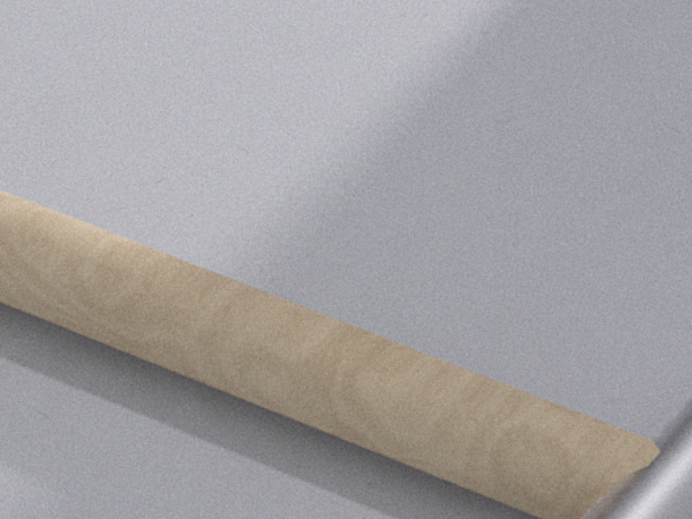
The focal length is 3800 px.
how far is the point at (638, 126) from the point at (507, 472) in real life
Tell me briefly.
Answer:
roughly 163 millimeters
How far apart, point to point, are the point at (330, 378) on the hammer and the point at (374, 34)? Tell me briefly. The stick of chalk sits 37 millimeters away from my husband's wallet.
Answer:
It's about 174 millimeters.
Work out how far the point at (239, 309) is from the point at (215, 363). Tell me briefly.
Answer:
That's roughly 14 millimeters.
